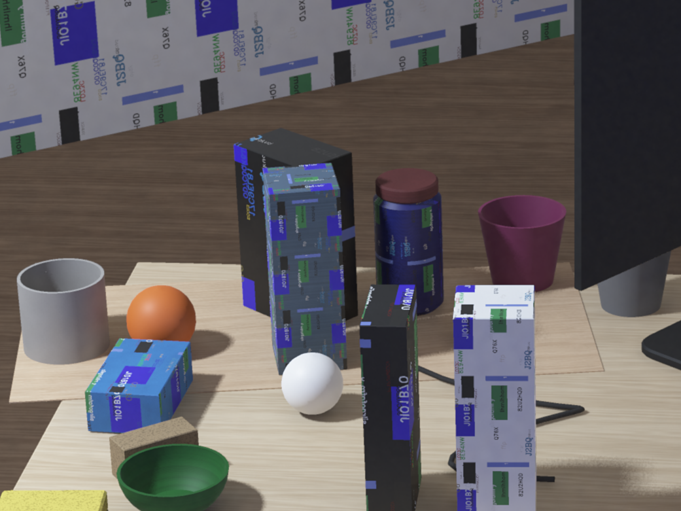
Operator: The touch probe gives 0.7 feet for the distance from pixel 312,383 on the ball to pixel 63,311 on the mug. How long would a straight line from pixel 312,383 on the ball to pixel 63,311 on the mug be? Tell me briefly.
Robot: 0.7 feet, as you mentioned.
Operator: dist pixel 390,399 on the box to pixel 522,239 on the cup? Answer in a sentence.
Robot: I get 1.2 feet.
